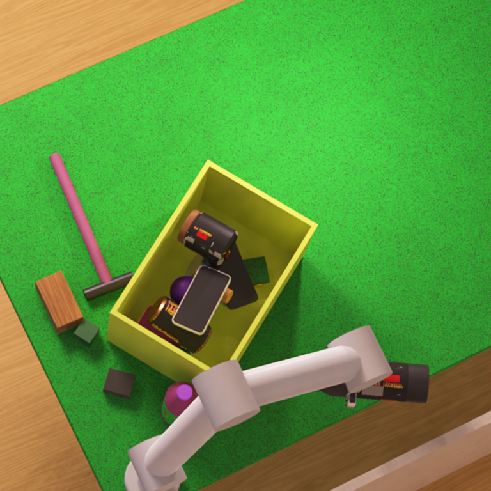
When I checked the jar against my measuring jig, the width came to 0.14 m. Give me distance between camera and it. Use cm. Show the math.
Real size = 14.0 cm (as stated)
Endpoints: (184, 223), (231, 250)
Size in pixels = sqrt((231 - 184)^2 + (250 - 223)^2) = 54 px
Focal length: about 1670 px
Distance from the camera = focal length * real size / size in pixels = 1670 * 14.0 / 54 = 433.0 cm
